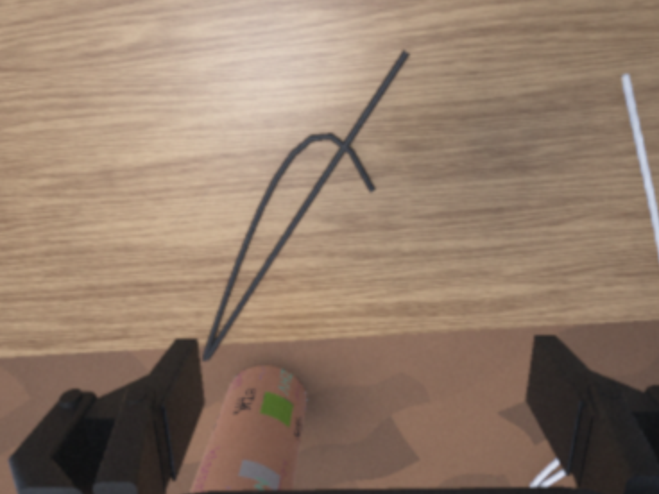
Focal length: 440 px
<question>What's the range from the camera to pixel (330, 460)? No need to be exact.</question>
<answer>35 cm, roughly.</answer>
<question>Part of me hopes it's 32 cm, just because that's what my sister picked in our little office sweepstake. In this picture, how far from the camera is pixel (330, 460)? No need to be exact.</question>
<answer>35 cm from the camera.</answer>
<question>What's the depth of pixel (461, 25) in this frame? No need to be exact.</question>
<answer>I'd estimate 21 cm.</answer>
